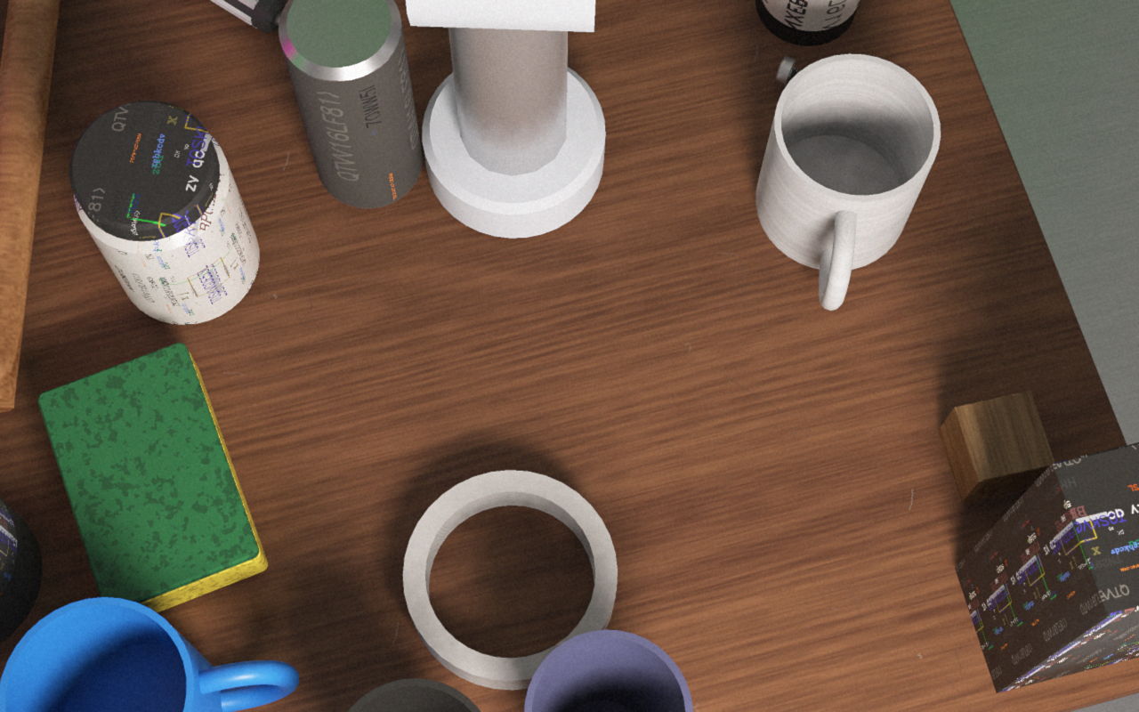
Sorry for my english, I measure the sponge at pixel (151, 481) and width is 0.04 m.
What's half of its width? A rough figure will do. 0.02 m
